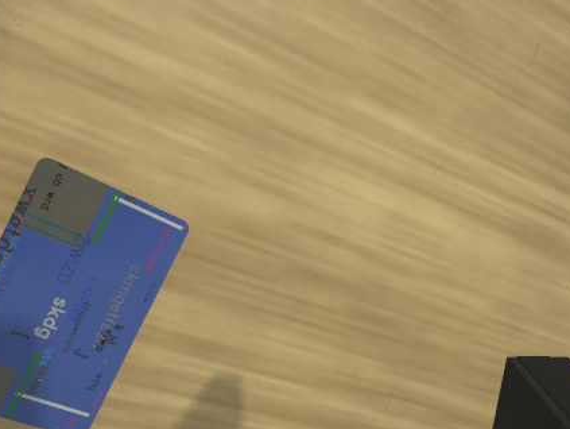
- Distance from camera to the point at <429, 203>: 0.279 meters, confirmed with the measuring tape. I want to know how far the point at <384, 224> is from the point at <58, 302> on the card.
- about 0.161 meters
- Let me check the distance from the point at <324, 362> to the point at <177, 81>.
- about 0.158 meters
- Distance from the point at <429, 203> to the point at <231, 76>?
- about 0.123 meters
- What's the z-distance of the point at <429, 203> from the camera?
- 0.279 meters
